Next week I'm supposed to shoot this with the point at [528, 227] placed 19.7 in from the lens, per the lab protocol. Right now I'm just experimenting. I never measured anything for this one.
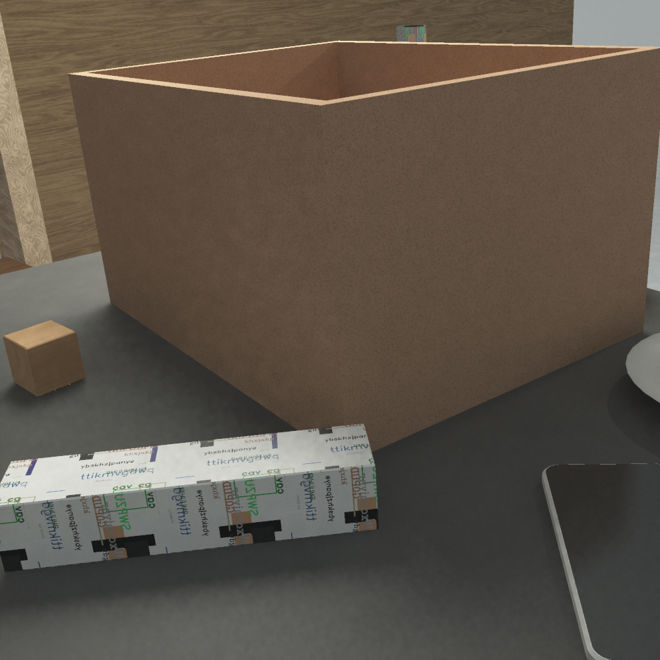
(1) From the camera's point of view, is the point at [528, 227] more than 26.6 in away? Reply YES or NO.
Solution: NO
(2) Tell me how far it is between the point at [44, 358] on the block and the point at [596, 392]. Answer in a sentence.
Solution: The segment joining the point at [44, 358] on the block and the point at [596, 392] has a length of 16.2 in.
